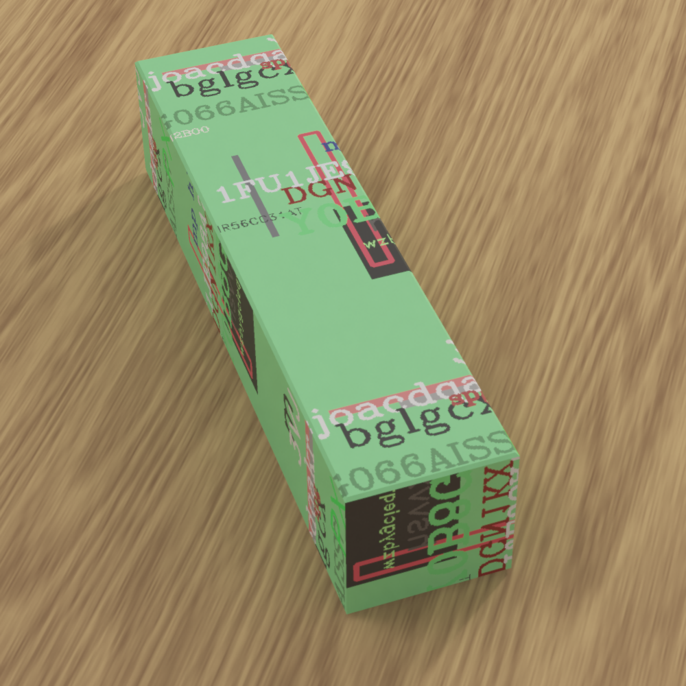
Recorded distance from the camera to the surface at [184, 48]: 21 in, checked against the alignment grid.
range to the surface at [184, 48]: 21 in
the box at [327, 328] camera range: 15 in
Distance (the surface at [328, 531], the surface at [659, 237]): 5 in
